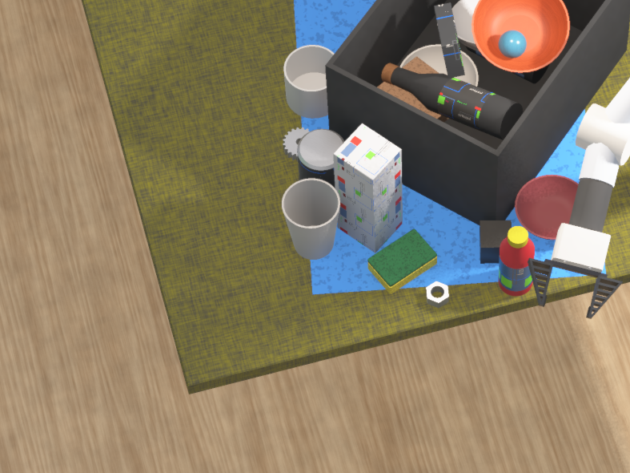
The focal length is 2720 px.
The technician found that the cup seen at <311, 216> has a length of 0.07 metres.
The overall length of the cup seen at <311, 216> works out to 0.07 metres.
